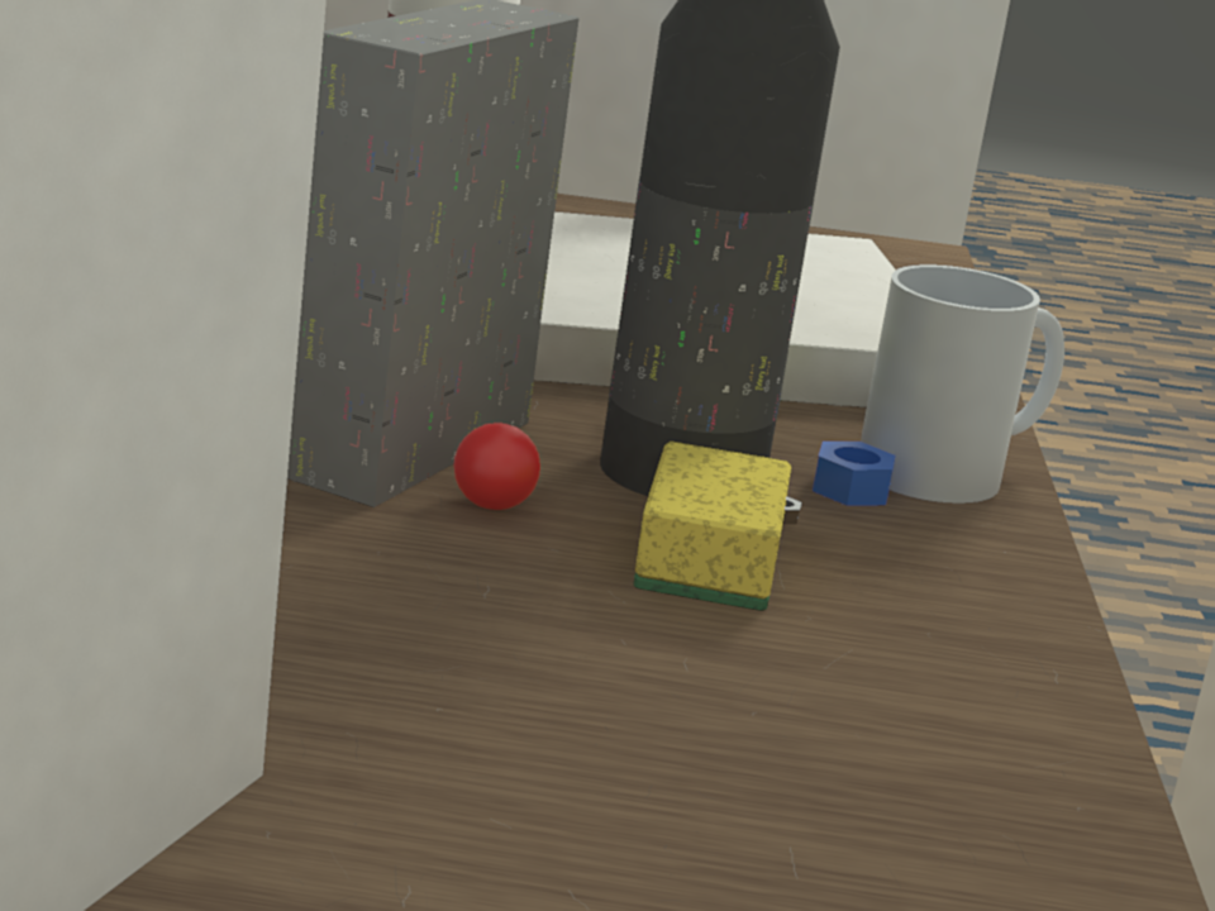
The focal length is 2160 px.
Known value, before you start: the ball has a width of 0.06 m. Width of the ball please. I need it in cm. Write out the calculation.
Real size ≈ 6.0 cm, as given
No estimate is needed, so the answer is 6.0 cm.
